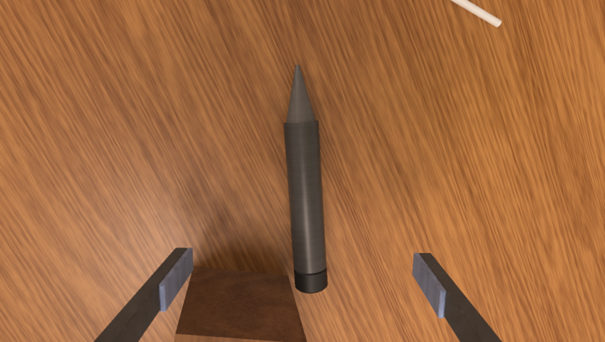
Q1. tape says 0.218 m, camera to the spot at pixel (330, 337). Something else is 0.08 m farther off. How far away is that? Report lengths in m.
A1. 0.298 m

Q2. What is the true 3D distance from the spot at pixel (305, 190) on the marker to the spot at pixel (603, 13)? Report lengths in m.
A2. about 0.183 m

